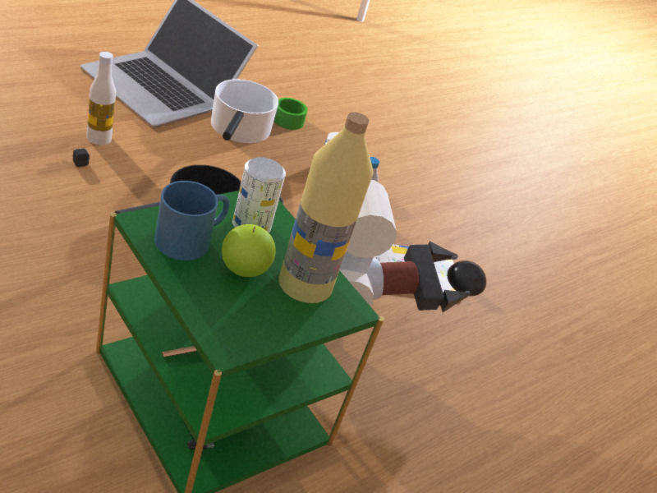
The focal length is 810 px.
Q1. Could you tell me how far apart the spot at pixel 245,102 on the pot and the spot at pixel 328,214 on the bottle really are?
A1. roughly 1190mm

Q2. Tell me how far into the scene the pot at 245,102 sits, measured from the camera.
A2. 2253mm or so.

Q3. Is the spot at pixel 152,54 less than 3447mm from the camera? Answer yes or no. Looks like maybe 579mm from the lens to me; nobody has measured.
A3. yes

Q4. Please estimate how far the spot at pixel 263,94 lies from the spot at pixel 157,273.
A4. It's about 1110mm.

